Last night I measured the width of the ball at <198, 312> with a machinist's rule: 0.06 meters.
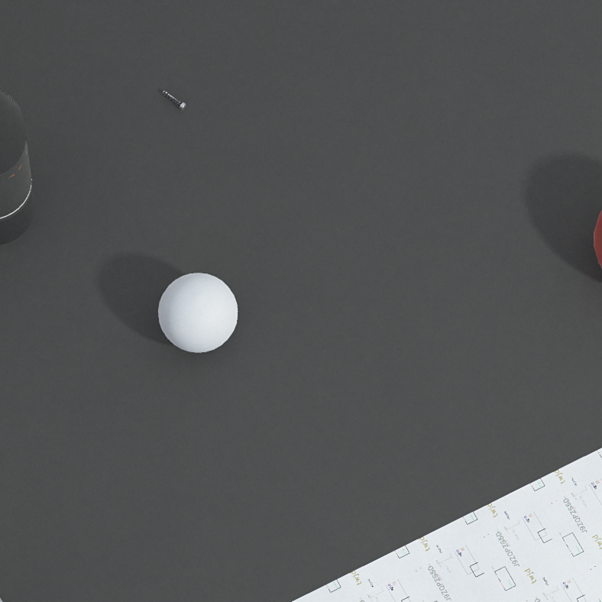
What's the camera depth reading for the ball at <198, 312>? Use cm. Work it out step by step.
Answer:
Physical size = 6.0 cm (your figure)
Edges: (158, 312), (237, 312)
Size in the image = 237 - 158 = 79 px
Focal length: about 2870 px
Depth = focal length * physical size / size in the image = 2870 * 6.0 / 79 = 218.0 cm
